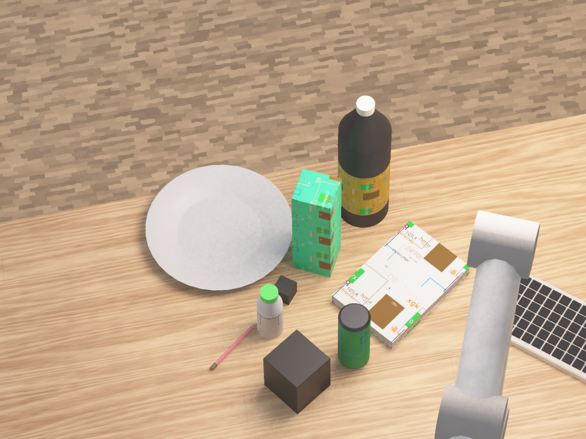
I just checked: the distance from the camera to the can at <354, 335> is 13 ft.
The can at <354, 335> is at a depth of 13 ft.
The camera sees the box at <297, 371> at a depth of 13 ft.
